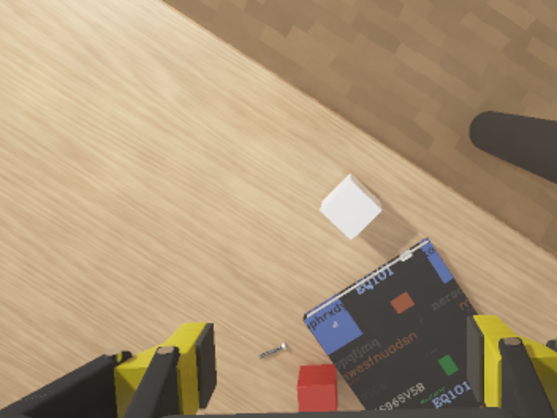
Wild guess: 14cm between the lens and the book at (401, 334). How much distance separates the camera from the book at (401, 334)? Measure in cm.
46.2
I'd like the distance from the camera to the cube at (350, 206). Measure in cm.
41.4
